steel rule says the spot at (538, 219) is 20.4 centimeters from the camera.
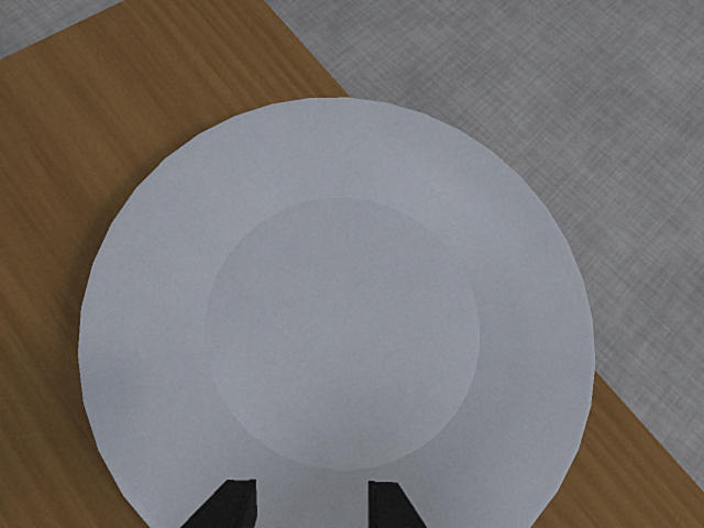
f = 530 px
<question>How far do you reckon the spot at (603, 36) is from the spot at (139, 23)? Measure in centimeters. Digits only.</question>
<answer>21.6</answer>
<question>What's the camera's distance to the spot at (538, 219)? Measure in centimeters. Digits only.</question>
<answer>20.4</answer>
